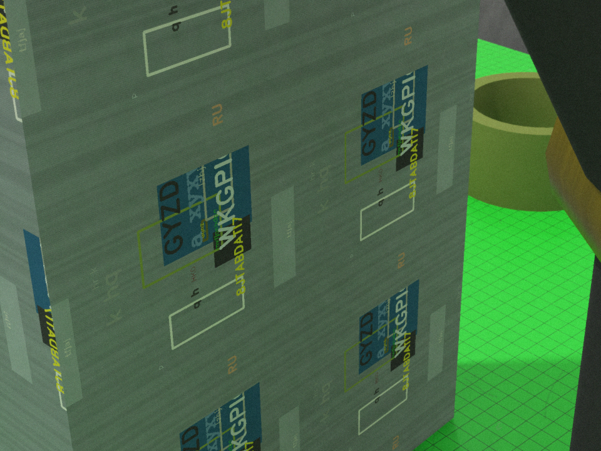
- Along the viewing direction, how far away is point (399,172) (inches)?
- around 14.8in
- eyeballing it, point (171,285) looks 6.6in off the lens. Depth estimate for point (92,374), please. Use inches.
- around 11.7in
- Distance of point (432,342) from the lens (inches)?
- around 17in
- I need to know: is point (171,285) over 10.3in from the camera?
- yes
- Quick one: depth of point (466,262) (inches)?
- around 22.8in
